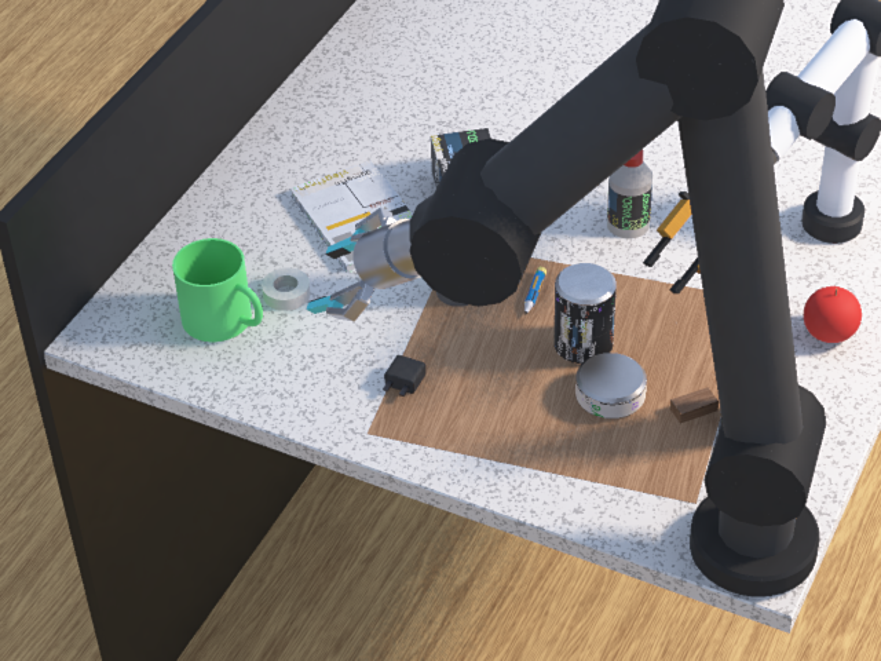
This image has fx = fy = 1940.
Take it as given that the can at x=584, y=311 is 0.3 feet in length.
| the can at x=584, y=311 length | 0.3 feet. |
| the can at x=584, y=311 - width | 0.2 feet. |
